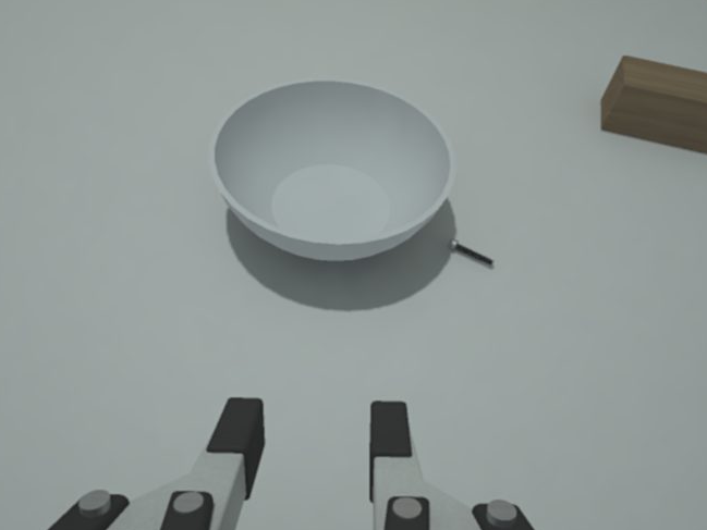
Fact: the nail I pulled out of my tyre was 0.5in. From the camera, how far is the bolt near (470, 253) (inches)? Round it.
Around 12in
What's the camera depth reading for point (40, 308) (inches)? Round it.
Around 10in
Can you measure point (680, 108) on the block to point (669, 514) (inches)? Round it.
Around 10in
